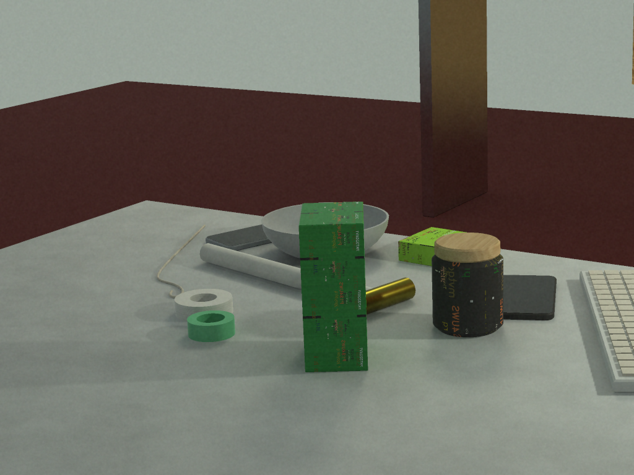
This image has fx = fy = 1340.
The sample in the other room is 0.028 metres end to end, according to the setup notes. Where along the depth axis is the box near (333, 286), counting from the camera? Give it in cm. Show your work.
True size ≈ 17.7 cm
Edges: (330, 202), (335, 371)
Size in the image = √((335 − 330)² + (371 − 202)²) = 169 px
Distance = focal length × true size / size in the image = 1340 × 17.7 / 169 = 140.3 cm
